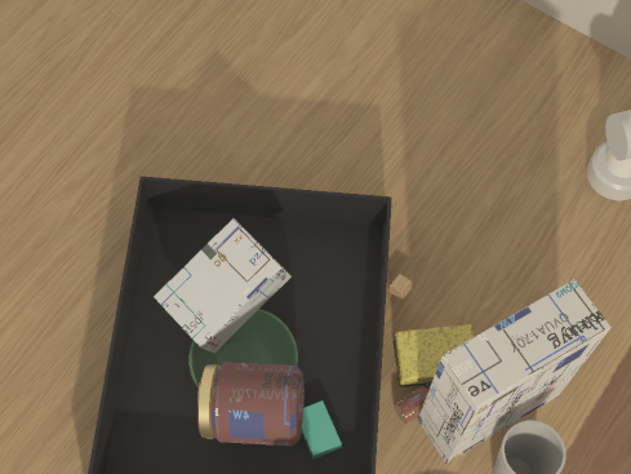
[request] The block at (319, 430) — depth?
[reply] ~117.7 cm
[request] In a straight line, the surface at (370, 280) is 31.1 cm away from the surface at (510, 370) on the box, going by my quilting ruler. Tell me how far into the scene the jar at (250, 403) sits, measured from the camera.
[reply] ~108.2 cm
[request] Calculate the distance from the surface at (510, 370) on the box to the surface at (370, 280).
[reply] 31.1 cm
